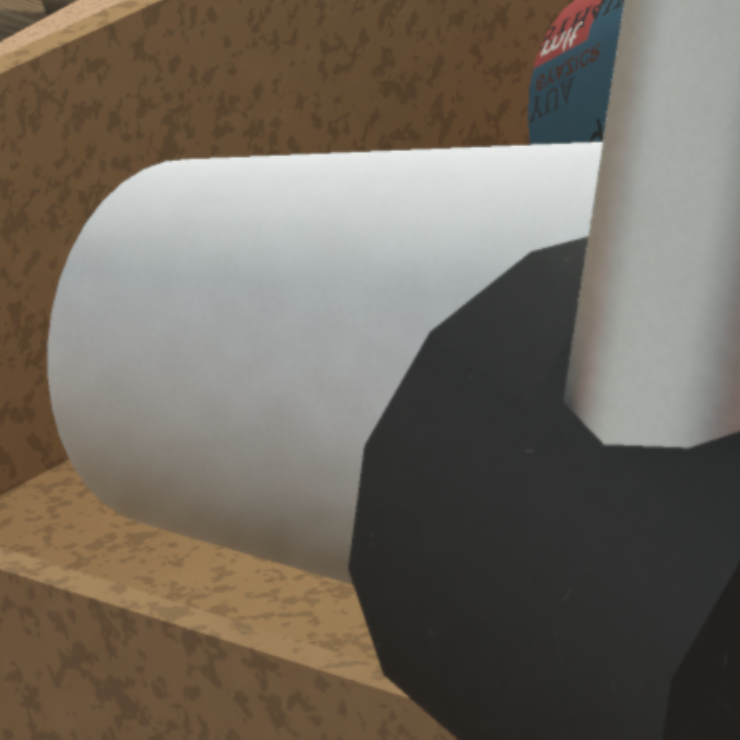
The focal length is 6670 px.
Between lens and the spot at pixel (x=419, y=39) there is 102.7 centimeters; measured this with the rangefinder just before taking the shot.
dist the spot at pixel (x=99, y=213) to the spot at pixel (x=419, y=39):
18.7 centimeters
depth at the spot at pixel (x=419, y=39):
102.7 centimeters
